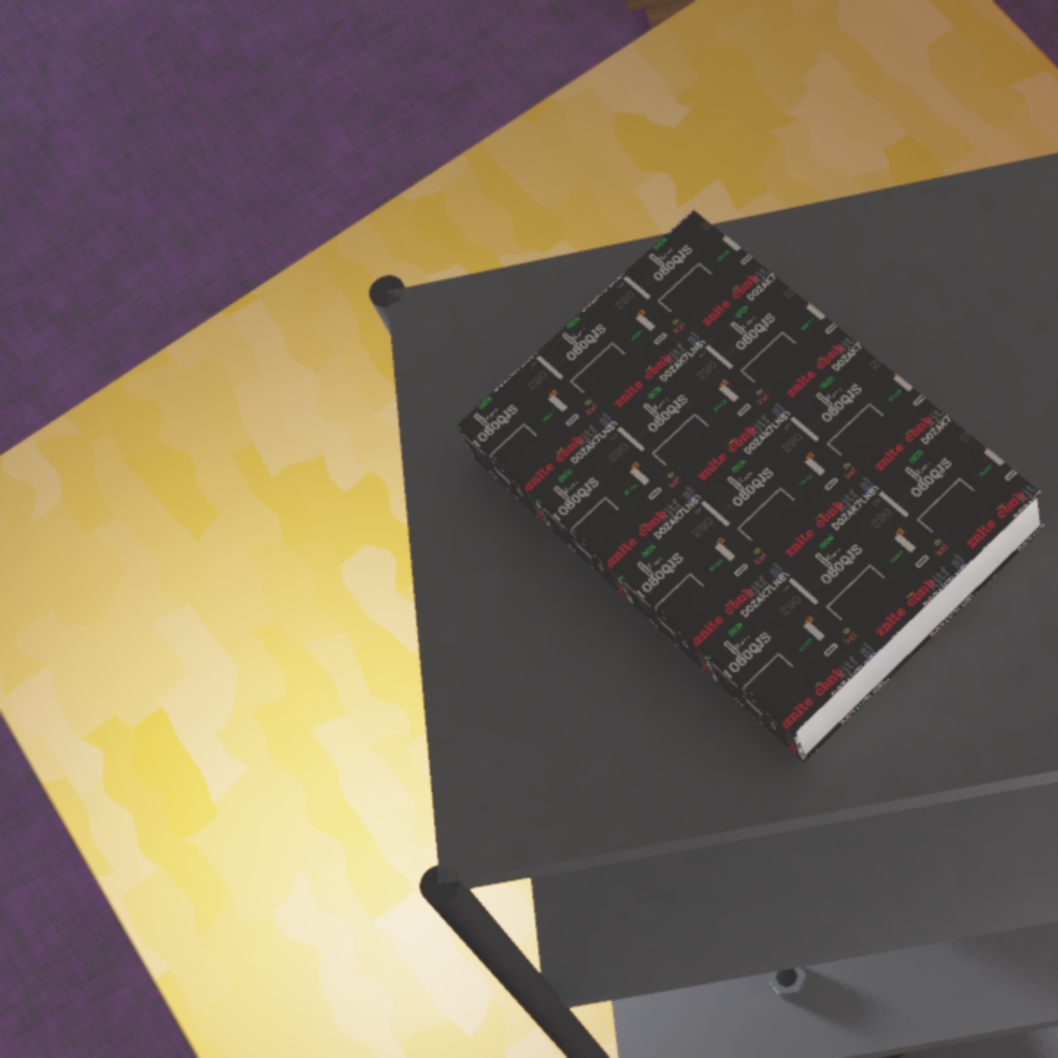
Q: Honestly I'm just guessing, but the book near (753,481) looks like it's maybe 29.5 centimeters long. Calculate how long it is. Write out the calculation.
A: Depth ≈ 114.8 cm
Opposite edges: (581, 313), (932, 636)
Size in the image = sqrt((932 - 581)^2 + (636 - 313)^2) = 477 px
Focal length ≈ 2550 px
Real size = depth * size in the image / focal length = 114.8 * 477 / 2550 = 21.5 cm
